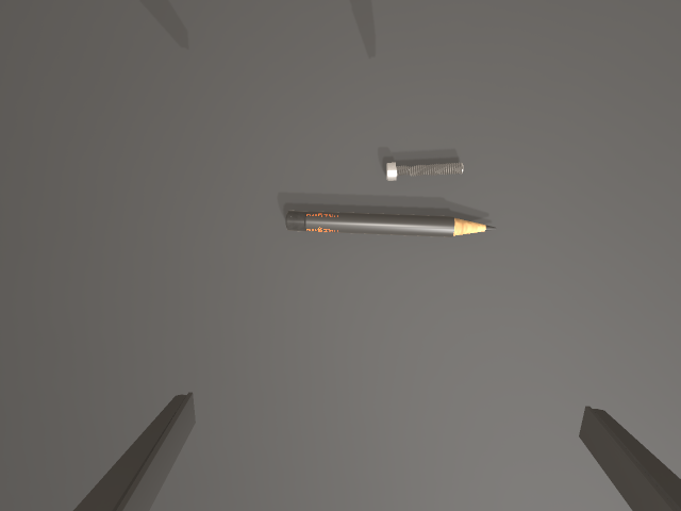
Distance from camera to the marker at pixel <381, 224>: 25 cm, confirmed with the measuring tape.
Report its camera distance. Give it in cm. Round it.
25 cm.
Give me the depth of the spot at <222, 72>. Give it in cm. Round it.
25 cm.
